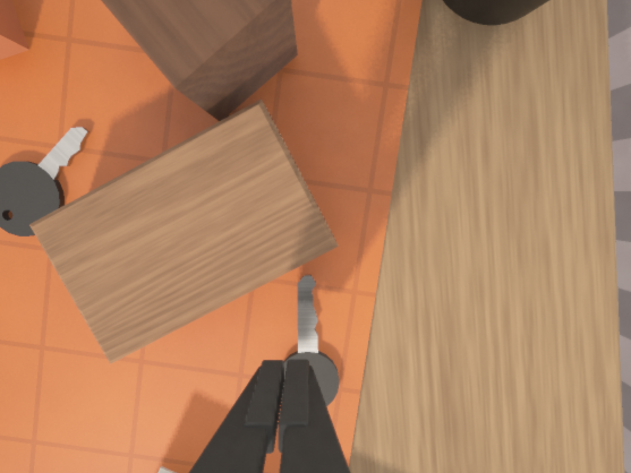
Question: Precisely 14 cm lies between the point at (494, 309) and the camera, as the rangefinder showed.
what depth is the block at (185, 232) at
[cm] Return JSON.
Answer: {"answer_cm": 11}

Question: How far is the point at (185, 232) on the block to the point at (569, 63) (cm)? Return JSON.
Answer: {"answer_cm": 12.5}

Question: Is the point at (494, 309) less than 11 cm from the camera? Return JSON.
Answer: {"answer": false}

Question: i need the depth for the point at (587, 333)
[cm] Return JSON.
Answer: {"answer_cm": 14.1}

